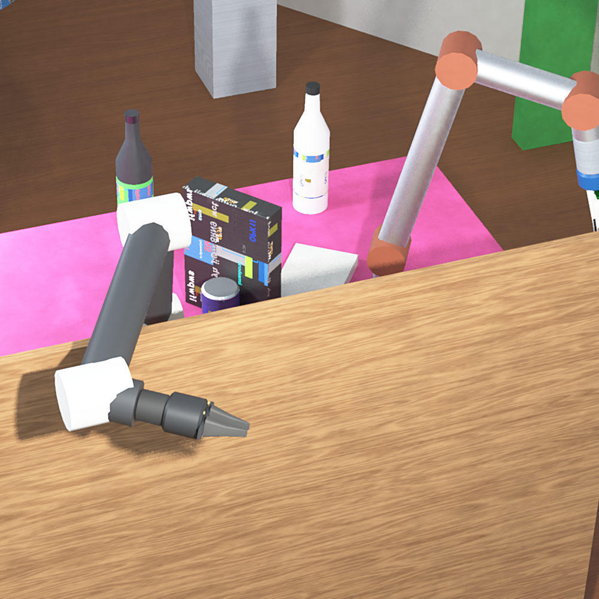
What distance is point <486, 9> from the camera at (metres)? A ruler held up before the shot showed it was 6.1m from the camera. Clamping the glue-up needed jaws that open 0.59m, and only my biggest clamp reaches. 6.1
